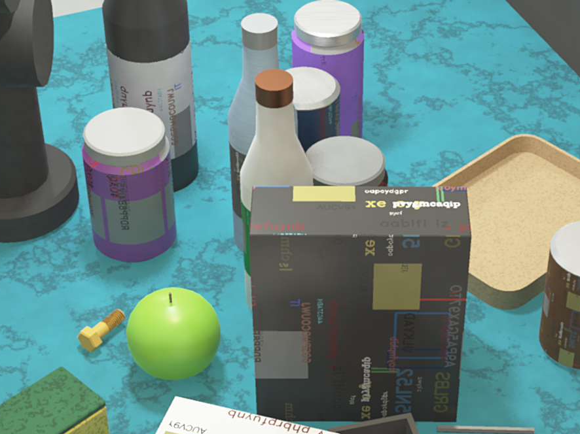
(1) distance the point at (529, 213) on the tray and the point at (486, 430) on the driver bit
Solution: Around 0.28m, point to point.
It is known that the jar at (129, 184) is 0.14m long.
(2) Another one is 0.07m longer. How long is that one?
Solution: That would be 0.21m.
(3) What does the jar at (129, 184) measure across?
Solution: 0.08m wide.
